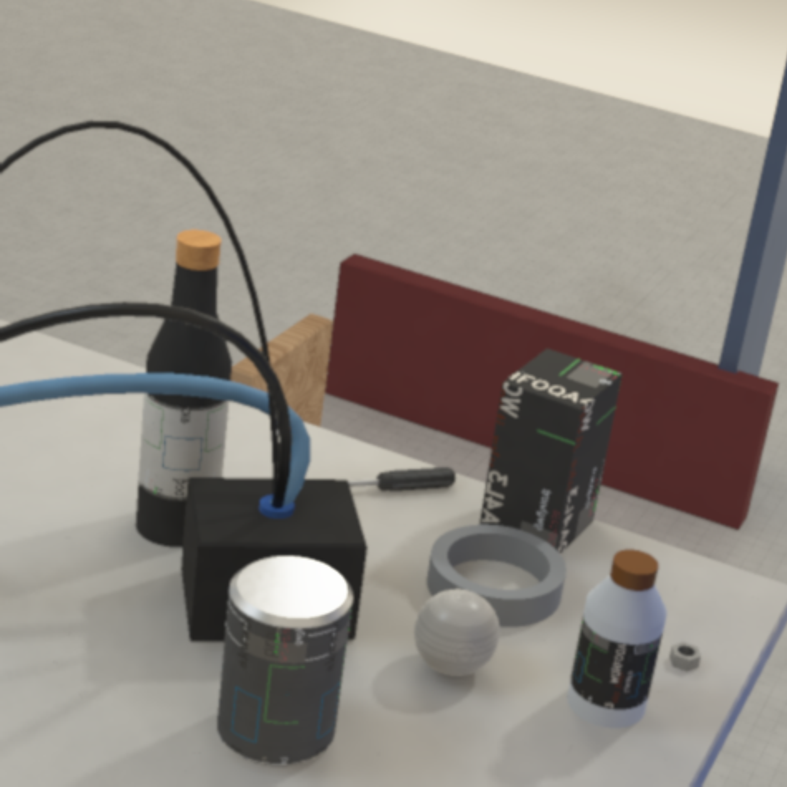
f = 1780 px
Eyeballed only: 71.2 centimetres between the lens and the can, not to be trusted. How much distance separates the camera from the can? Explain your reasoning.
Actual size ≈ 12.6 cm
Edges: (274, 764), (294, 558)
Size in the image = sqrt((294 - 274)^2 + (764 - 558)^2) = 207 px
Distance from the camera = focal length * actual size / size in the image = 1780 * 12.6 / 207 = 108.3 cm
